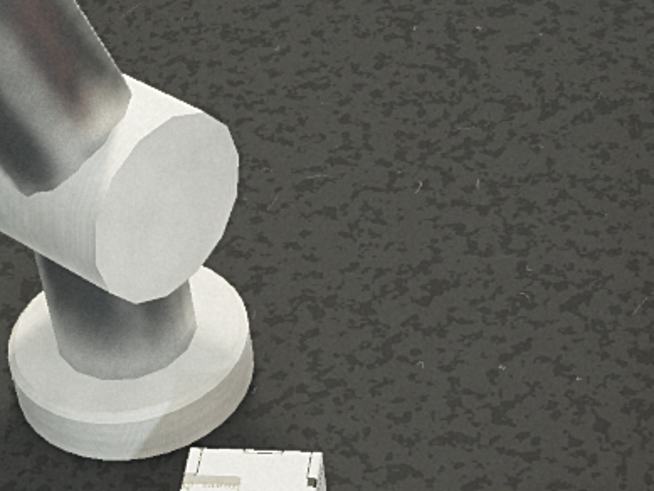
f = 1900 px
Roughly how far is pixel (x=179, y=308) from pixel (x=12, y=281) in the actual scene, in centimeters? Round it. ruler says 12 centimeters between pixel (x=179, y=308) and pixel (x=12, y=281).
12 centimeters
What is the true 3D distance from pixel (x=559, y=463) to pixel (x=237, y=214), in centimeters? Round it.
20 centimeters
